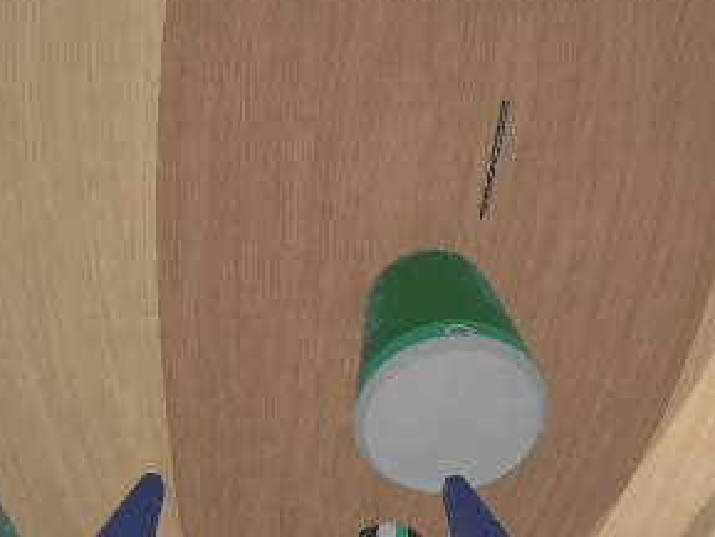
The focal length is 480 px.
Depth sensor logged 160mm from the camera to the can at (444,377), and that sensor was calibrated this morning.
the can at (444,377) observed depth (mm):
160
